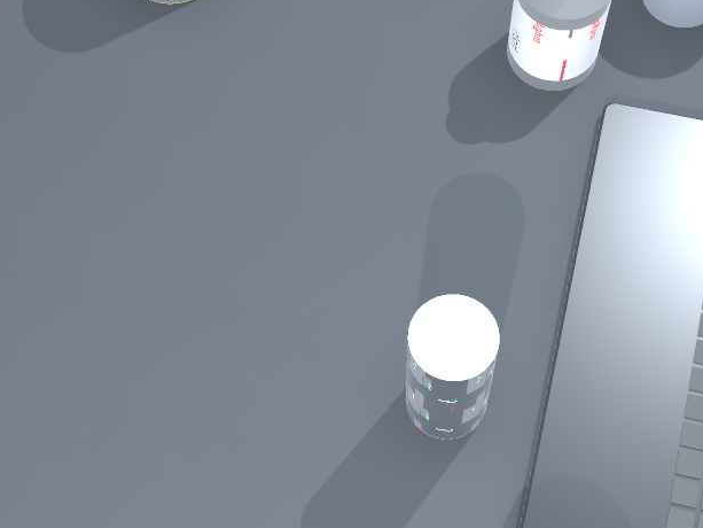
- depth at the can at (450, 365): 878 mm
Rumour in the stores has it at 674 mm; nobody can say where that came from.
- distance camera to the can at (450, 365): 878 mm
